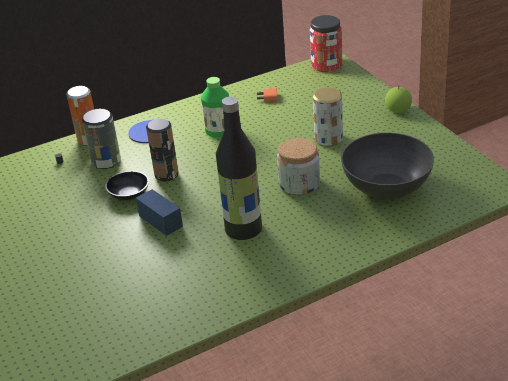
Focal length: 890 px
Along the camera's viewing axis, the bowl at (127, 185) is 1.94 m out.
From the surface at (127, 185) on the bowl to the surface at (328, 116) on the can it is 0.47 m.
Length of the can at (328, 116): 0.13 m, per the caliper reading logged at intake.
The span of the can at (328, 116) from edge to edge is 0.06 m.
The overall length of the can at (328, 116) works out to 0.13 m.
